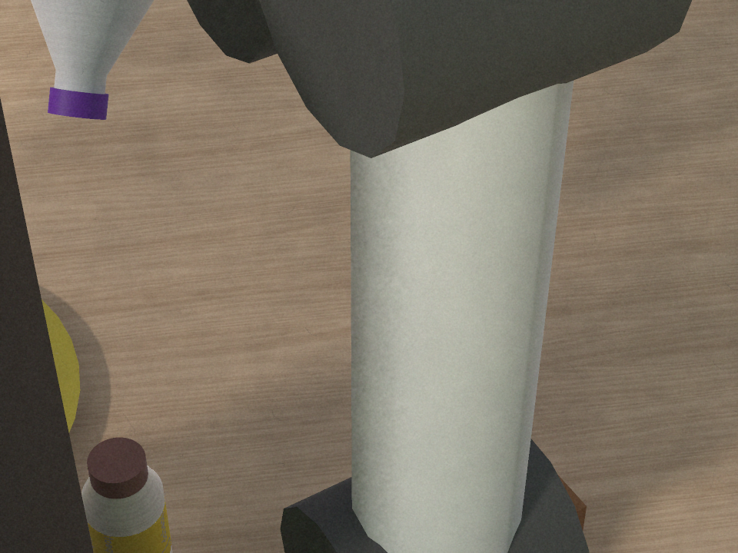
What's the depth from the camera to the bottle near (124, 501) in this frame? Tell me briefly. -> The camera is 32.8 in from the bottle near (124, 501).
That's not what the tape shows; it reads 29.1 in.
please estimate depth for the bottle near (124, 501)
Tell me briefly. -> The depth is 29.1 in.
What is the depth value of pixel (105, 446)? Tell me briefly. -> It's 29.3 in away.
